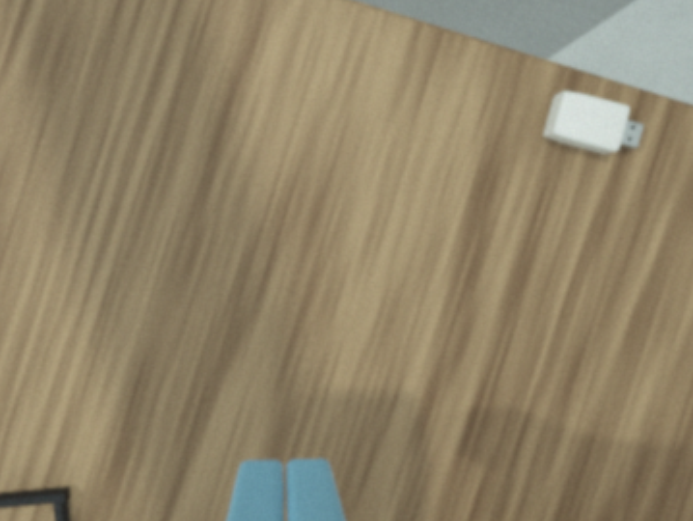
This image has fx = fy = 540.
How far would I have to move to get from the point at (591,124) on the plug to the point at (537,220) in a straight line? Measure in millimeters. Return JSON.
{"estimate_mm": 34}
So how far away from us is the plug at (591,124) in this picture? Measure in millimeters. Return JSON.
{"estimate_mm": 175}
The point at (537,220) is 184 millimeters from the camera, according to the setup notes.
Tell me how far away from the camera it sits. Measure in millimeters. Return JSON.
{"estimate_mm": 184}
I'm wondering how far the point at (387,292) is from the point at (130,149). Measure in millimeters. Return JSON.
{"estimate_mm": 98}
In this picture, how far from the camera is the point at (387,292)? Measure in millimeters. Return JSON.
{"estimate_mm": 182}
